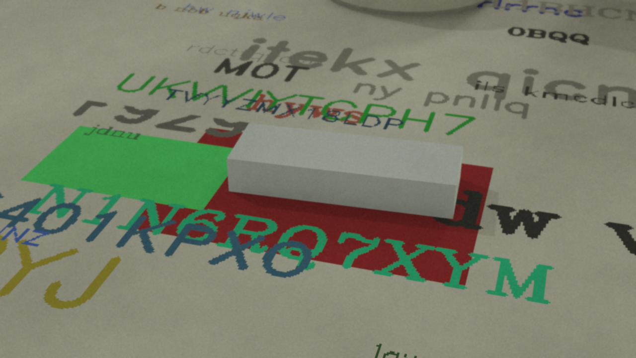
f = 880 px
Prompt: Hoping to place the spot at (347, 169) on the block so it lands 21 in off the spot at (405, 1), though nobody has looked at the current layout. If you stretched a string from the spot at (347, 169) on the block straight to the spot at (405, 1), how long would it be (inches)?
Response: 8

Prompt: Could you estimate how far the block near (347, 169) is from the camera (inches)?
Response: 13

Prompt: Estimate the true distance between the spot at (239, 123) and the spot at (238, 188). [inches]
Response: 2

